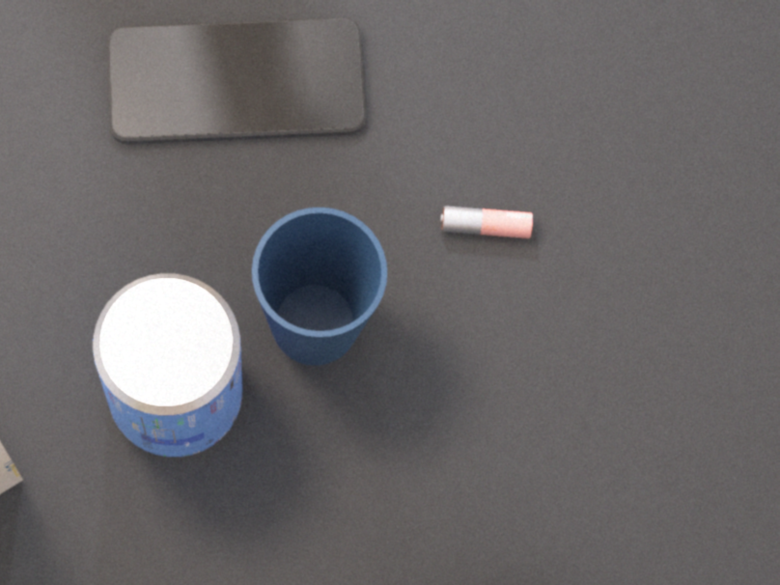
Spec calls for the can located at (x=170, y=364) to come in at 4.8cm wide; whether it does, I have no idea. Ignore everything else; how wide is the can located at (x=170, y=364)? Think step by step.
Depth: about 100.5 cm
Edges: (102, 386), (239, 343)
Span in the image = sqrt((239 - 102)^2 + (386 - 343)^2) = 144 px
Focal length: about 2010 px
Real span = depth * span in the image / focal length = 100.5 * 144 / 2010 = 7.2 cm
